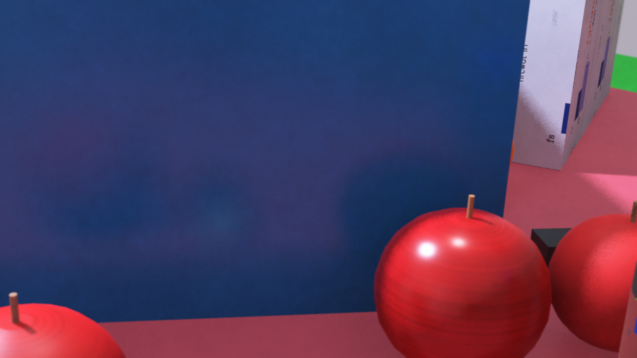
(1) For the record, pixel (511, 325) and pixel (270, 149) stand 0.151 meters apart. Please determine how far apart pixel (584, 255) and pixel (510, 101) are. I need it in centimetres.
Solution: 8.9 cm
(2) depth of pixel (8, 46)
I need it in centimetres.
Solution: 41.2 cm
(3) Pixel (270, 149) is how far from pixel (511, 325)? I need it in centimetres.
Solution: 15.1 cm
